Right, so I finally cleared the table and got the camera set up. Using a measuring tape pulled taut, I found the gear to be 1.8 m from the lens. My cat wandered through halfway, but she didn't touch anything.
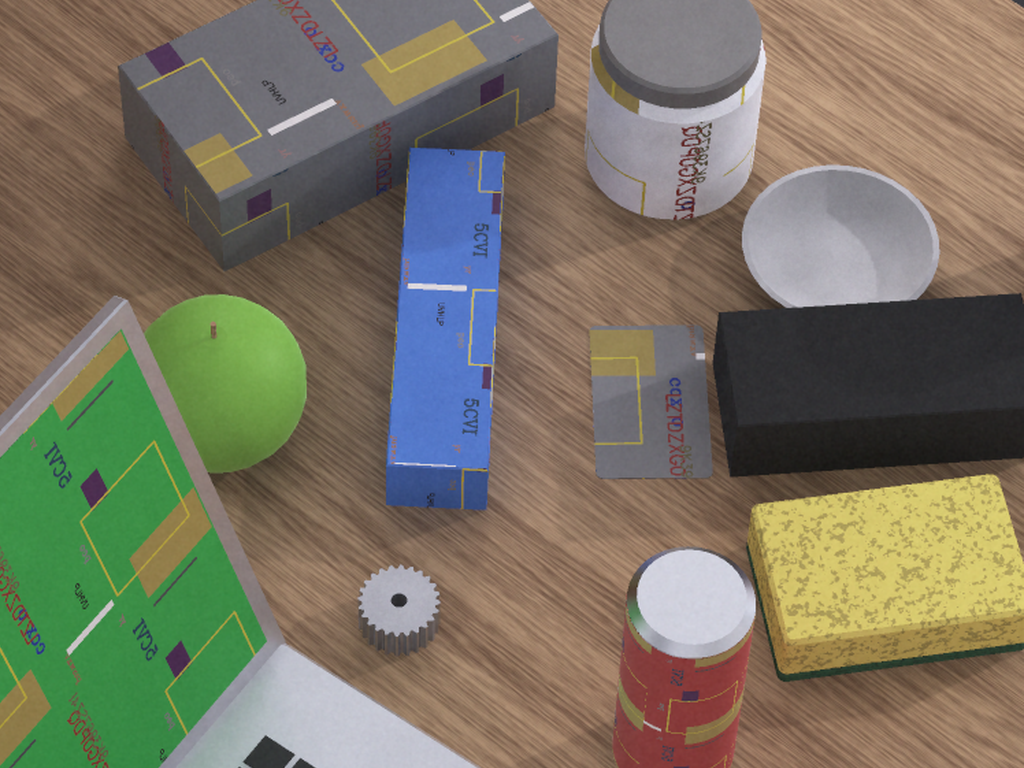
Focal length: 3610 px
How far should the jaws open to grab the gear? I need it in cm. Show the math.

Distance from the camera = 180.0 cm (as stated)
Edges: (359, 611), (440, 611)
Apparent size = 440 - 359 = 81 px
Real size = distance from the camera · apparent size / focal length = 180.0 · 81 / 3610 = 4.0 cm
